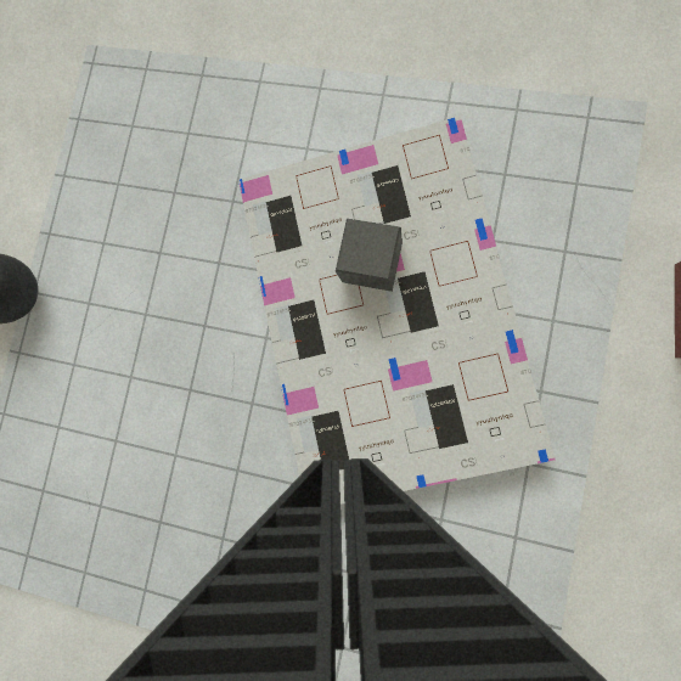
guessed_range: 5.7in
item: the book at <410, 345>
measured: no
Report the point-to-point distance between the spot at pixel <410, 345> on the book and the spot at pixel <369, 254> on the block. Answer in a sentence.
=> That's roughly 2.2in.
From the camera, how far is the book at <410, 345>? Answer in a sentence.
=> Its depth is about 11.1in.
